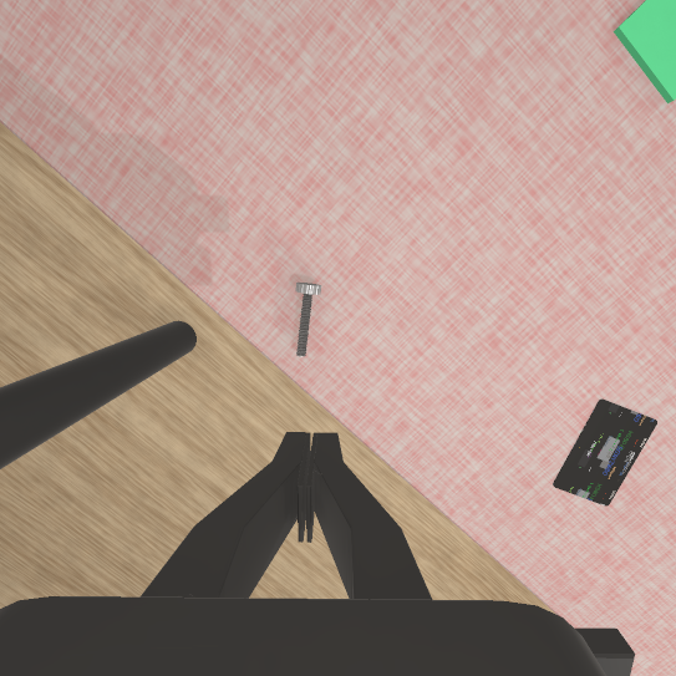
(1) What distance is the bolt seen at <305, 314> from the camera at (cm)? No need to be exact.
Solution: 31
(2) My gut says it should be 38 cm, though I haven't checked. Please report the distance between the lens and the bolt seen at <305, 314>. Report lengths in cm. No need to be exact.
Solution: 31
